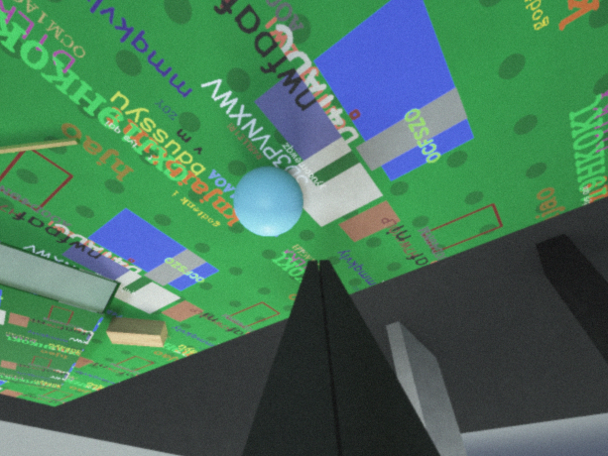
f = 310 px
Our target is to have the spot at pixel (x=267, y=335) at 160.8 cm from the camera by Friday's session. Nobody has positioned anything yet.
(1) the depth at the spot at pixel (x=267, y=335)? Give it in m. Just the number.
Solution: 1.862
